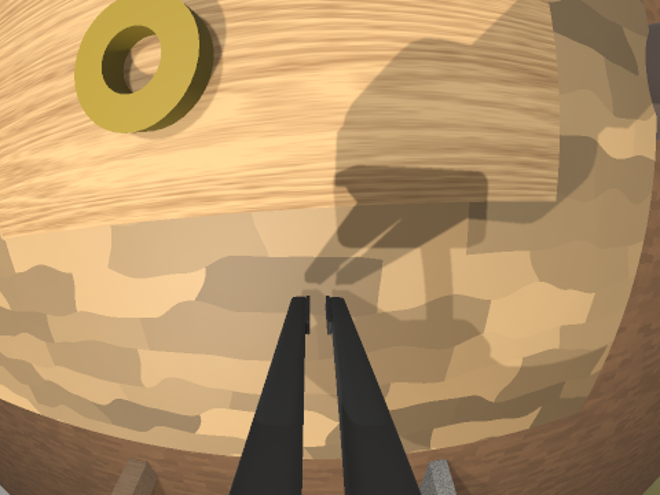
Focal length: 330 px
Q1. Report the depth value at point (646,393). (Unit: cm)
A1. 115.4 centimetres

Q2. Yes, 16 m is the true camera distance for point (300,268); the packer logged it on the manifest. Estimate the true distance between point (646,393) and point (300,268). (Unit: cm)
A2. 230.4 centimetres

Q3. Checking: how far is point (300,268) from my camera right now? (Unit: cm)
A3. About 16.1 centimetres, going by the photo. Is 16 m a typo?

